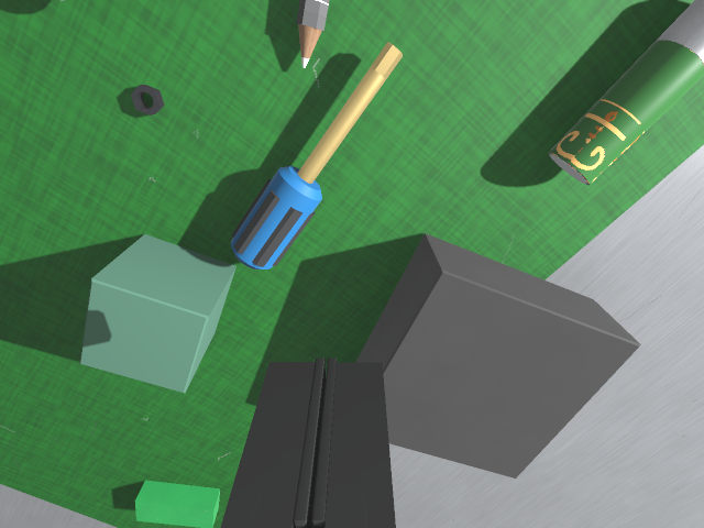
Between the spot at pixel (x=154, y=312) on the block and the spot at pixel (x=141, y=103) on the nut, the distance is 83 millimeters.
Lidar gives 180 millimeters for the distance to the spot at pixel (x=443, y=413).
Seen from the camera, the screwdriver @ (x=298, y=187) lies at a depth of 148 millimeters.
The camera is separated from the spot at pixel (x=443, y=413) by 180 millimeters.
